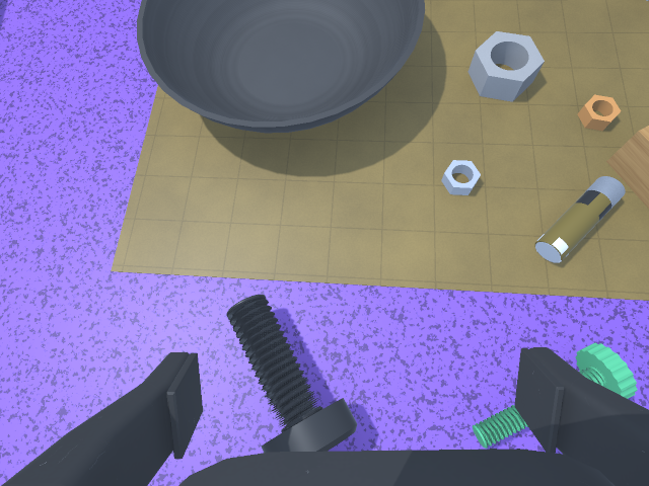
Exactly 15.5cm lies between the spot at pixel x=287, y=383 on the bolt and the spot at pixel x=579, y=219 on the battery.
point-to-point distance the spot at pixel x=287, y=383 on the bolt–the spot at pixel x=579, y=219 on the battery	15.5cm
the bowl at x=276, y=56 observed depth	26.3cm
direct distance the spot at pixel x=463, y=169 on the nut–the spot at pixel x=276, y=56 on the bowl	13.3cm
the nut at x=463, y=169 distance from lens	22.8cm
